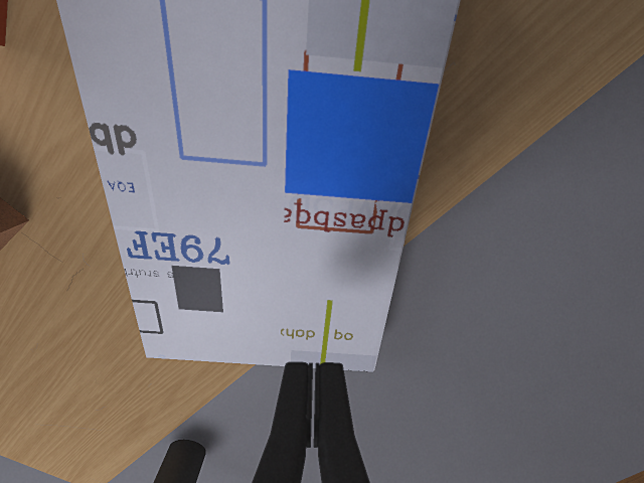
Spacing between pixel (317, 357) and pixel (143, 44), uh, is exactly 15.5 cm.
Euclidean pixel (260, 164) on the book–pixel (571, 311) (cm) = 19.5
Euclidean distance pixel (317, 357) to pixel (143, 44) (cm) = 15.5
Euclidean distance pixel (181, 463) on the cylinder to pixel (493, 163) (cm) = 28.4
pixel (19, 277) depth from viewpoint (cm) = 16.5
